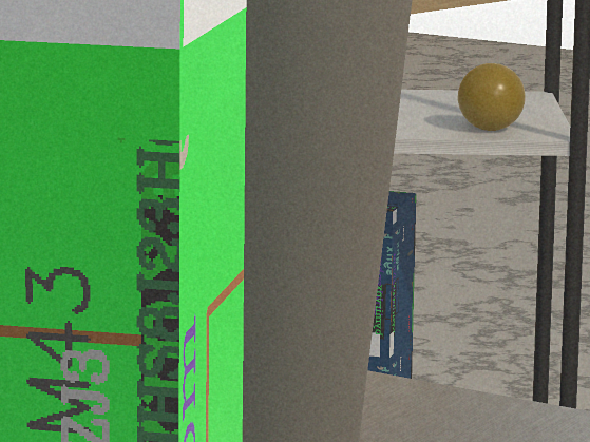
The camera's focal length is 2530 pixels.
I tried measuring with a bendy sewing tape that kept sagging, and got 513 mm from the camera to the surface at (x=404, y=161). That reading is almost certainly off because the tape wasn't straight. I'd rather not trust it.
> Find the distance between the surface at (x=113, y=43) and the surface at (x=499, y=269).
3249 mm
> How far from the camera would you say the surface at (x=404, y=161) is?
4254 mm
